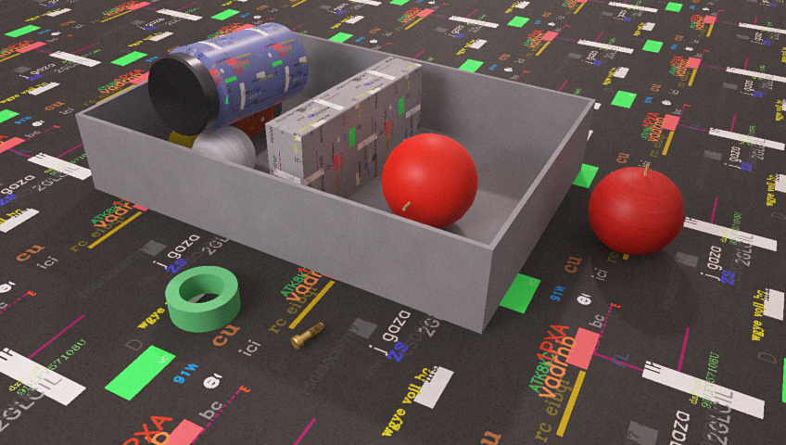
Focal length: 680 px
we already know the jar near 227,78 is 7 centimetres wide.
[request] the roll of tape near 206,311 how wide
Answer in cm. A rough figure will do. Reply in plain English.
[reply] 5 centimetres wide.
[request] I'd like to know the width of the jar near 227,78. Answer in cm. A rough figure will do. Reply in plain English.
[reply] 7 centimetres wide.
